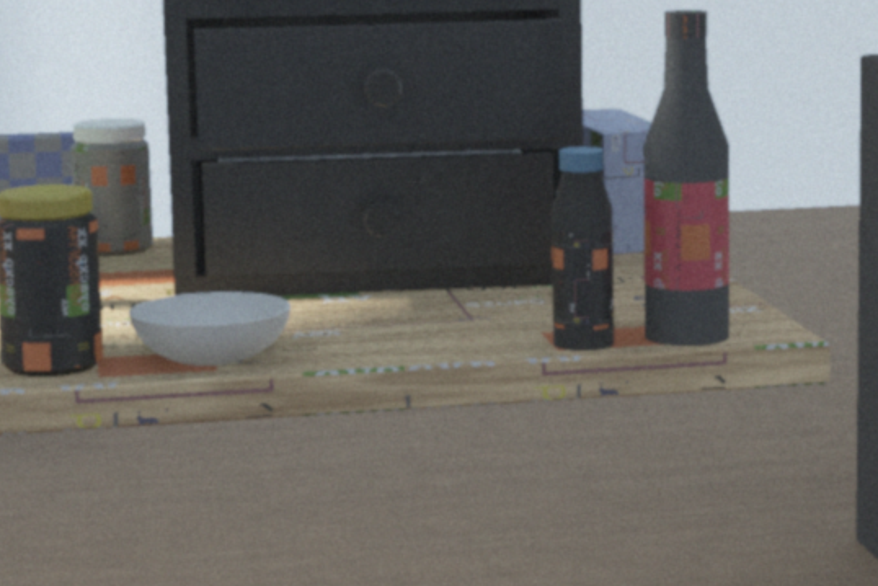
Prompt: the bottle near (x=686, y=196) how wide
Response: 0.06 m

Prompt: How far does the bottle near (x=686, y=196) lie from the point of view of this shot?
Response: 1.56 m

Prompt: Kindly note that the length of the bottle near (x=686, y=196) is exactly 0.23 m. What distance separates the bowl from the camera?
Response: 1.5 m

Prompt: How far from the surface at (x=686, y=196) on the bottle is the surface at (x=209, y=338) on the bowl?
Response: 0.34 m

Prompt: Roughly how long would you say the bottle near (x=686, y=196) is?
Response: 0.23 m

